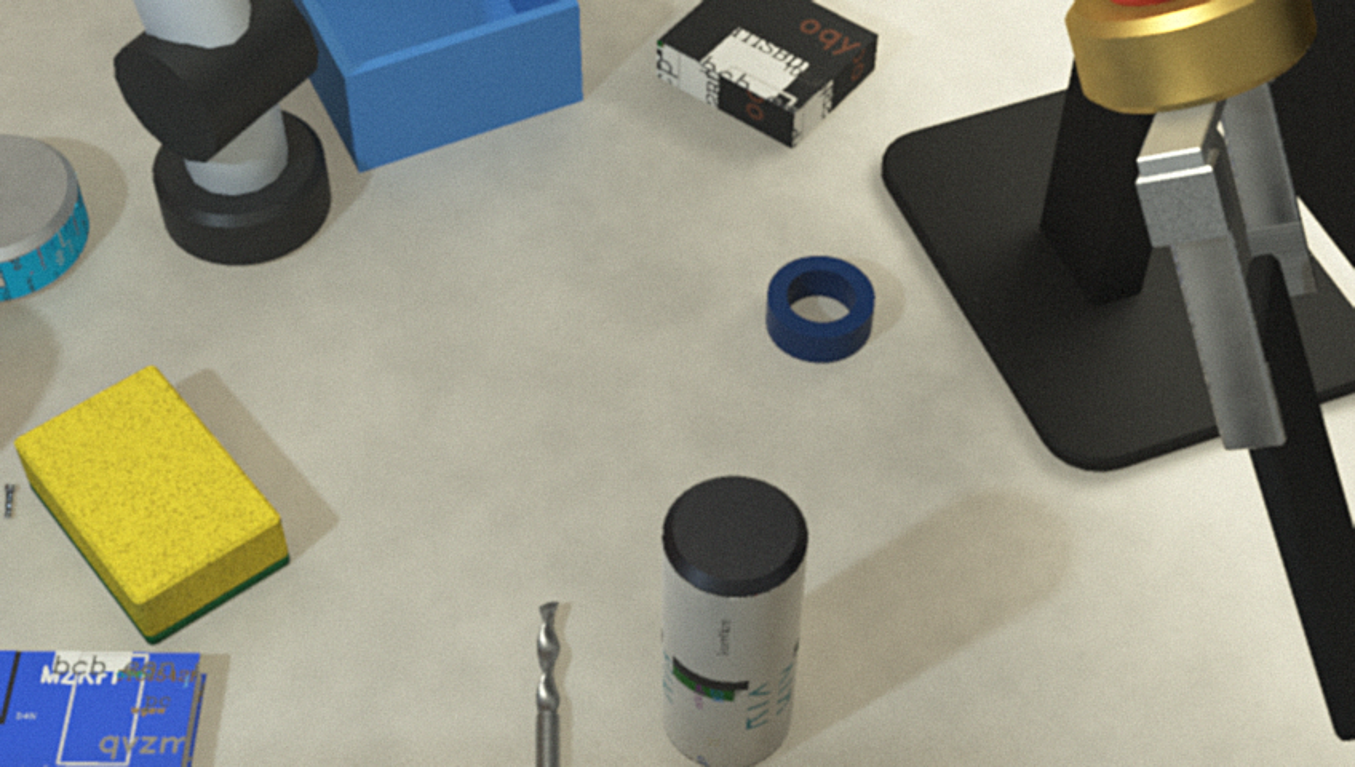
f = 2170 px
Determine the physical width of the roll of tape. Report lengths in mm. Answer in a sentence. The width of the roll of tape is 48 mm.
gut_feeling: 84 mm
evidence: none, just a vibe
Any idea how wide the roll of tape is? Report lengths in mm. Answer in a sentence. The span of the roll of tape from edge to edge is 48 mm.
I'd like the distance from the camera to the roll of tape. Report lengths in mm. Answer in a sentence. The camera sees the roll of tape at a depth of 986 mm.
